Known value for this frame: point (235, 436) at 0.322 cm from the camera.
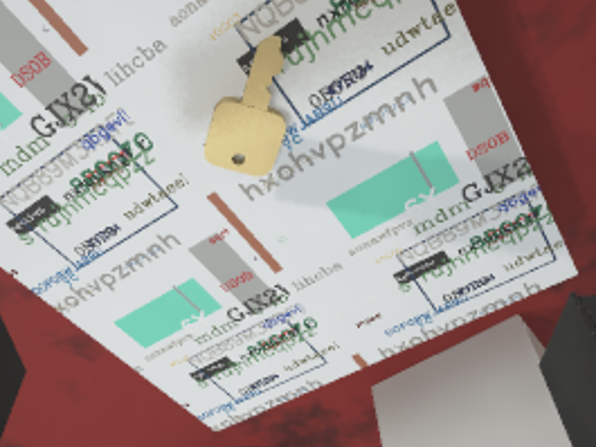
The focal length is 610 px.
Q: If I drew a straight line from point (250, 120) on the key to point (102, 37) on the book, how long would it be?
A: 0.045 meters
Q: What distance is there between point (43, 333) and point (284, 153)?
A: 0.154 meters
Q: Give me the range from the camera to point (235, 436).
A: About 0.322 meters, going by the photo. Is 0.322 cm a typo?
